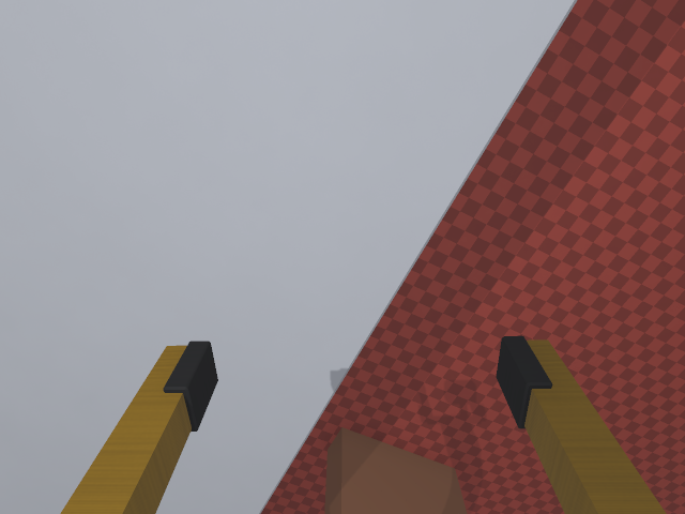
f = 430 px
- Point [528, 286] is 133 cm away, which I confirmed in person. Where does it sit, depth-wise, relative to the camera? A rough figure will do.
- 133 cm.
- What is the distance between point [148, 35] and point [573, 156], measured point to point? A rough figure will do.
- About 119 cm.
